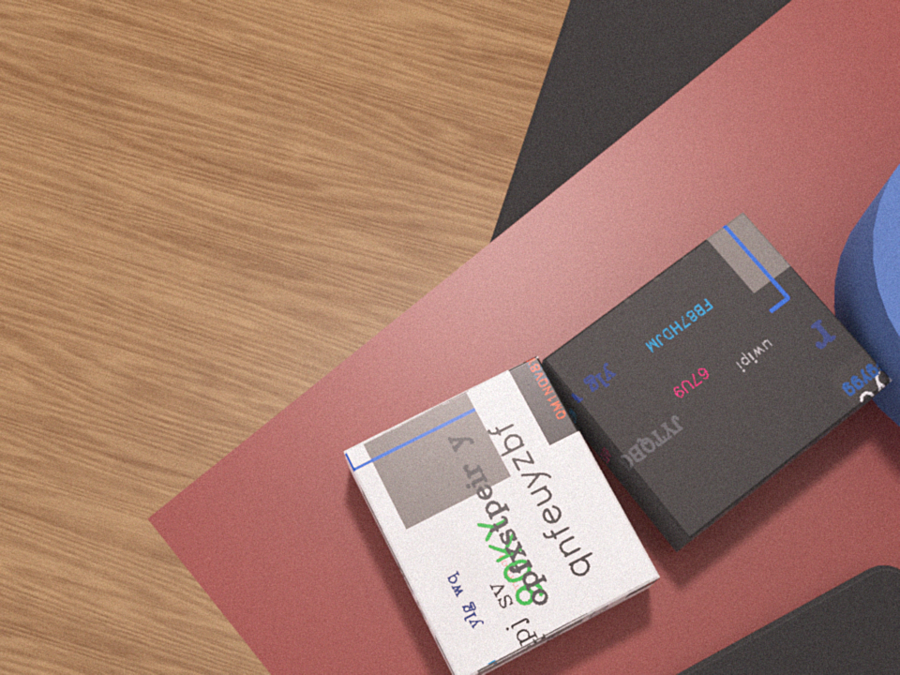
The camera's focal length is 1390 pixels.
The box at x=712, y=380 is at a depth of 0.455 m.
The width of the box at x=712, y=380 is 0.09 m.
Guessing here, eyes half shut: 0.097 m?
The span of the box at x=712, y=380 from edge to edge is 0.09 m.
